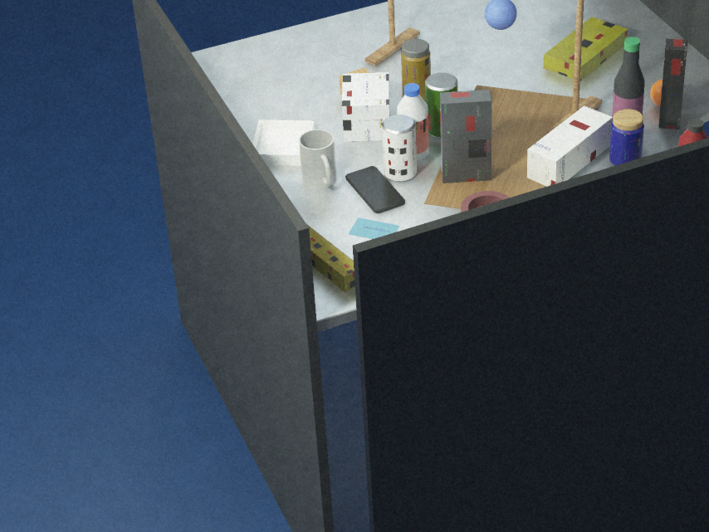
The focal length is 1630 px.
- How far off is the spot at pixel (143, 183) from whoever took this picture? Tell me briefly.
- Roughly 15.1 feet.
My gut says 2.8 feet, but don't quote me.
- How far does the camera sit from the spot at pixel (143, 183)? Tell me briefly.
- Looks like 15.1 feet.
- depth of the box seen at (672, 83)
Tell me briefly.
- Maybe 10.7 feet.
